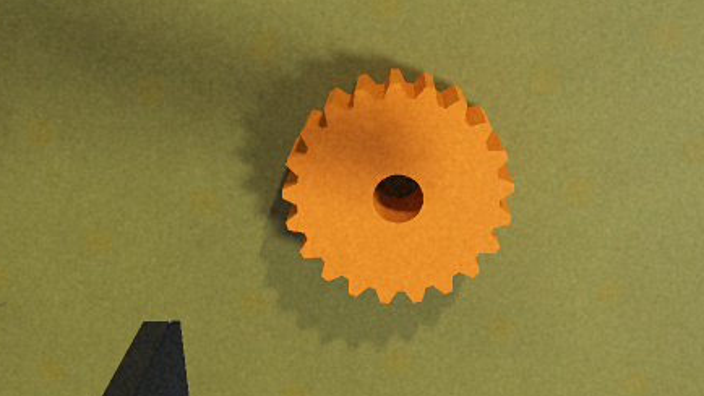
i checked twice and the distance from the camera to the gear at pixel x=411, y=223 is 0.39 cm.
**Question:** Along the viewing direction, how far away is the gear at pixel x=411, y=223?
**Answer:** 0.39 cm can't be right. It looks like about 19.6 cm.

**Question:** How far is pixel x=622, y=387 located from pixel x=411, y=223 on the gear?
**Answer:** 8.7 cm.

